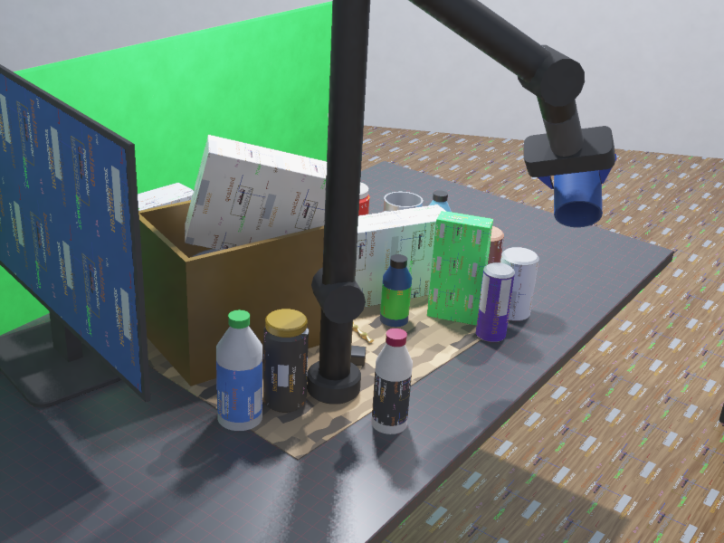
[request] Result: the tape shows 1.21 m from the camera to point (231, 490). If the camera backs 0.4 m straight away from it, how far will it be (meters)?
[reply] 1.61 m
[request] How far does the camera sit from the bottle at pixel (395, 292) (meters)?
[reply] 1.56 m
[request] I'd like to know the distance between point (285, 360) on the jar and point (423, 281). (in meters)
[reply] 0.44 m
